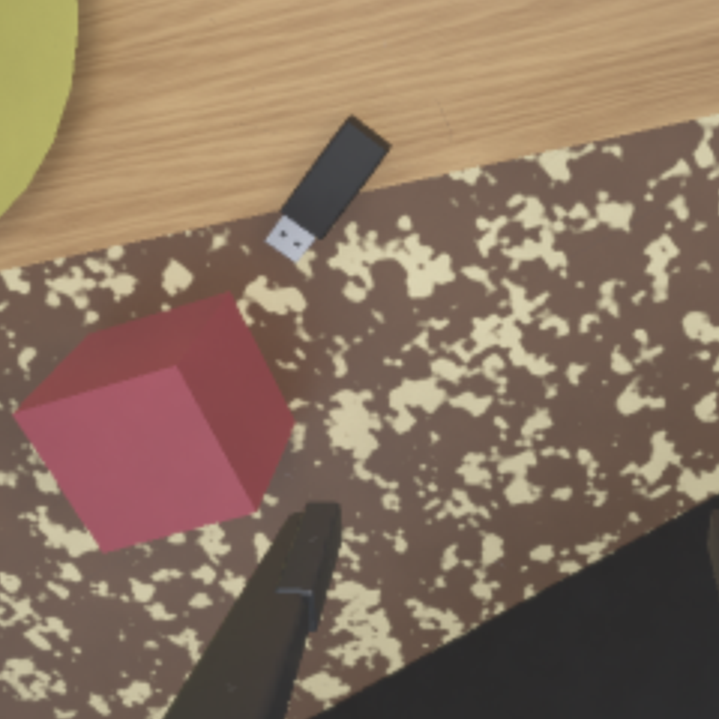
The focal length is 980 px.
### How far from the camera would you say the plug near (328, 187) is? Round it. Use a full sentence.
Relative to the camera, the plug near (328, 187) sits at a depth of 0.3 m.

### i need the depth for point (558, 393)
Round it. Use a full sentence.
The distance from the camera to point (558, 393) is 0.33 m.

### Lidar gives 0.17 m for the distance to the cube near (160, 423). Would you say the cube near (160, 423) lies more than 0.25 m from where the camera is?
no

